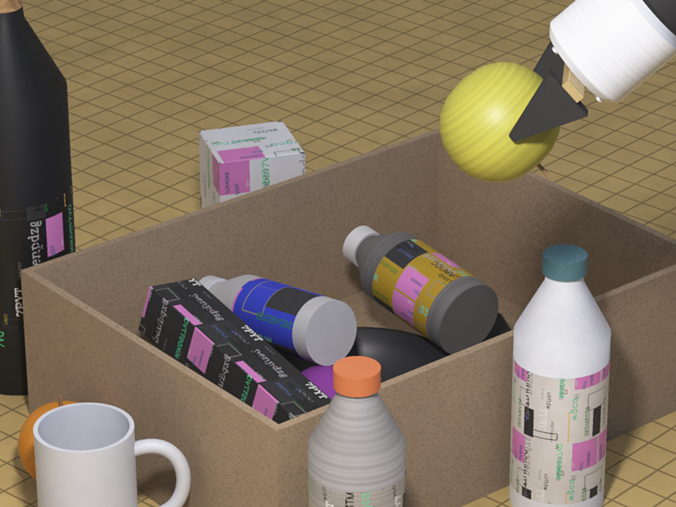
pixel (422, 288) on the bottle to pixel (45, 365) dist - 1ft
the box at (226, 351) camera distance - 6ft
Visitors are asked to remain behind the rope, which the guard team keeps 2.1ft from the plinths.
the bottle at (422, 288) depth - 7ft
